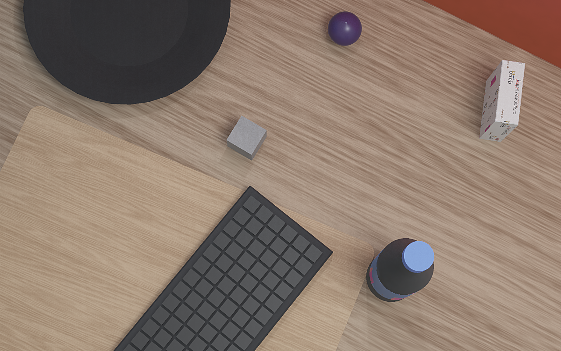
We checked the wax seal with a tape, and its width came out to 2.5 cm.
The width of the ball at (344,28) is 4.2 cm.
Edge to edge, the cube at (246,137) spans 3.9 cm.
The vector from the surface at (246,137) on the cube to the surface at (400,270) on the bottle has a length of 28.2 cm.
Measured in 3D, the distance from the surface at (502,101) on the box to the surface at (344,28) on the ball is 21.3 cm.
